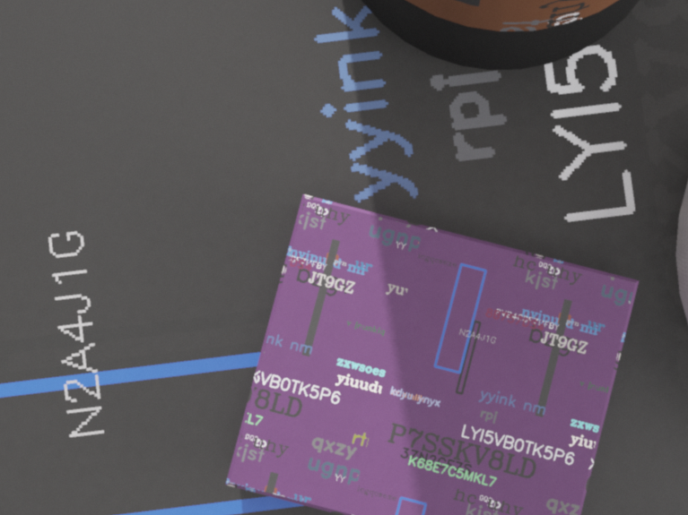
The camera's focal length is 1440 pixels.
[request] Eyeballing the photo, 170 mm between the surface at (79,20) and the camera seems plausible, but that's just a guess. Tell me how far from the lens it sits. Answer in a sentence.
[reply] The surface at (79,20) sits about 373 mm away.
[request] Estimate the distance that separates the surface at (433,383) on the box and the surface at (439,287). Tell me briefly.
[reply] 22 mm
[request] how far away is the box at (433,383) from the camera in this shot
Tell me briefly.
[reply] Maybe 332 mm.
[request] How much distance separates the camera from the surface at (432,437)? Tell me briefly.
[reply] 331 mm or so.
